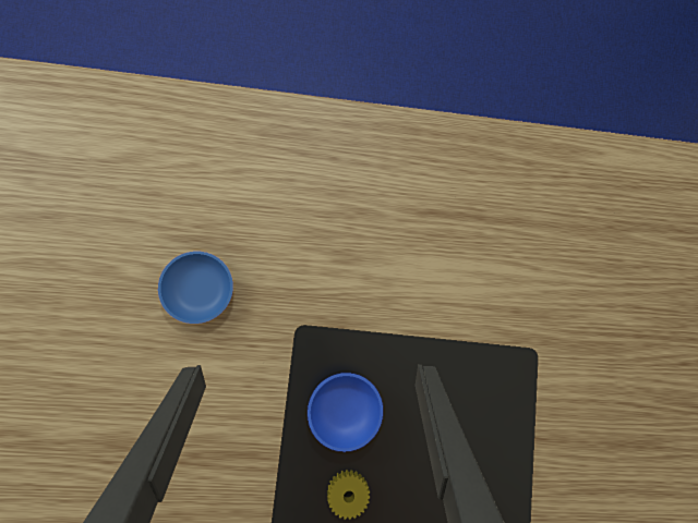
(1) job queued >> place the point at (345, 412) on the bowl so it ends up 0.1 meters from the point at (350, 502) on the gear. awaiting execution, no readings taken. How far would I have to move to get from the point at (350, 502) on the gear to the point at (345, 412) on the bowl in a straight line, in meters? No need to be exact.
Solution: 0.09
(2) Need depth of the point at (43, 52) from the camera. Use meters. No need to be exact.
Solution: 1.16
